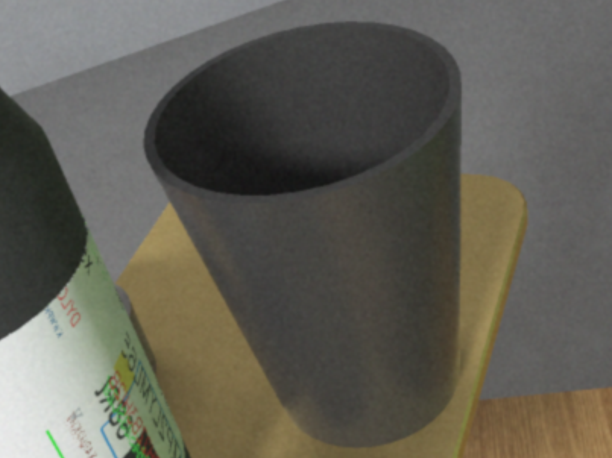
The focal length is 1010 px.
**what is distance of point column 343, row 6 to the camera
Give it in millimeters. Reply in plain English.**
Measured from the camera, point column 343, row 6 is 2737 mm away.

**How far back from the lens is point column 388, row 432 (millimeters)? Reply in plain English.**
The range from the camera to point column 388, row 432 is 304 mm.

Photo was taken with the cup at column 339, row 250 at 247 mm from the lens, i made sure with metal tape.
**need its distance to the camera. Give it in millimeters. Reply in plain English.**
Measured from the camera, the cup at column 339, row 250 is 247 mm away.

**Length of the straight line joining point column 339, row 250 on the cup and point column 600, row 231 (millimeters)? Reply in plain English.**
The Euclidean distance from point column 339, row 250 on the cup to point column 600, row 231 measures 1673 mm.

